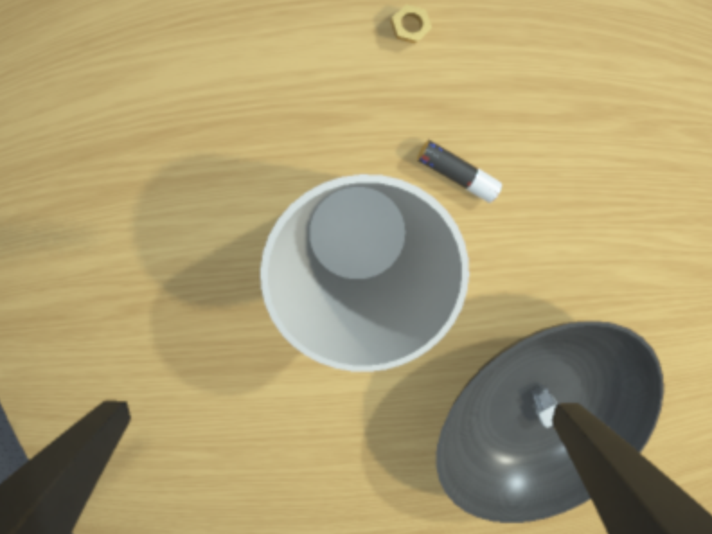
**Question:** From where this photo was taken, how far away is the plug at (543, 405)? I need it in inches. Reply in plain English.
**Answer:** Measured from the camera, the plug at (543, 405) is 11.8 inches away.

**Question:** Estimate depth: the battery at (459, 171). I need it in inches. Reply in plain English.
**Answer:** The camera sees the battery at (459, 171) at a depth of 9.8 inches.

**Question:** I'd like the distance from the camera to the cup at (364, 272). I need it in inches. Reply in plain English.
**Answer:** The depth of the cup at (364, 272) is 10.8 inches.

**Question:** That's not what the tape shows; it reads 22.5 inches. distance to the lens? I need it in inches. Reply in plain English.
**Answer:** The cup at (364, 272) has a depth from the camera of 22.5 inches.

